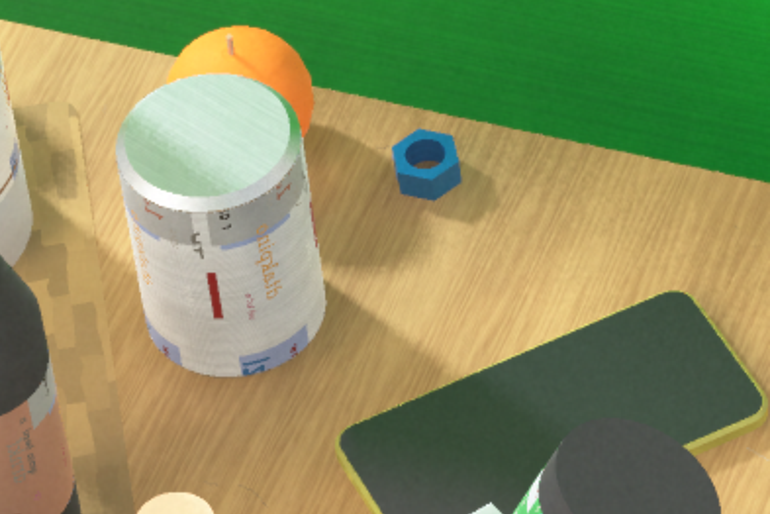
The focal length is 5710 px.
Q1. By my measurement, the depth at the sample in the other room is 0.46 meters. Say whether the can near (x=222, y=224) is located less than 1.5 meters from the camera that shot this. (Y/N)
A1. N

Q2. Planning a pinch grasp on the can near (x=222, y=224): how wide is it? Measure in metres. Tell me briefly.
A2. That'd be about 0.07 meters.

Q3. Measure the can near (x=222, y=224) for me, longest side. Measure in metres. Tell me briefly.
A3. I'd say 0.13 meters.

